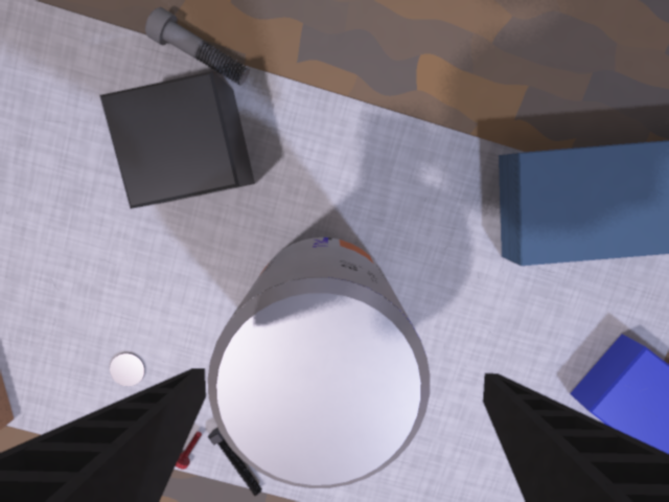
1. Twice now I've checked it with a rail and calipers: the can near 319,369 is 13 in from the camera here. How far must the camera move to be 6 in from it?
7 in
